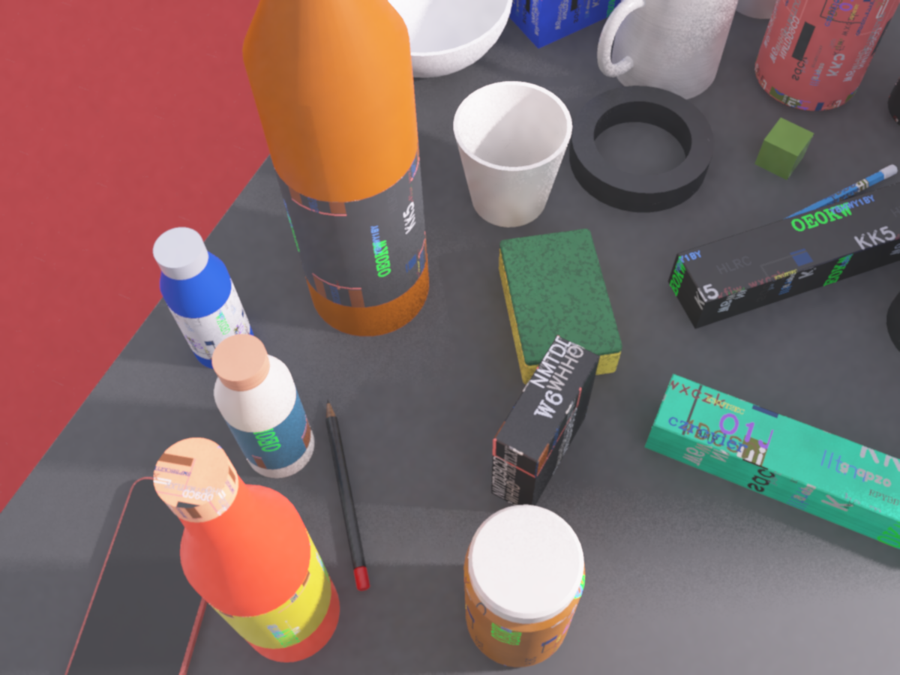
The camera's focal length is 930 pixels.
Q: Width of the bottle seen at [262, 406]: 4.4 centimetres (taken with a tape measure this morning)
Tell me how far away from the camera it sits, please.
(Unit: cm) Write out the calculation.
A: Physical size = 4.4 cm (given)
Edges: (226, 422), (295, 388)
Size in the image = √((295 − 226)² + (422 − 388)²) = 77 px
Depth = focal length × physical size ÷ size in the image = 930 × 4.4 ÷ 77 = 53.1 cm
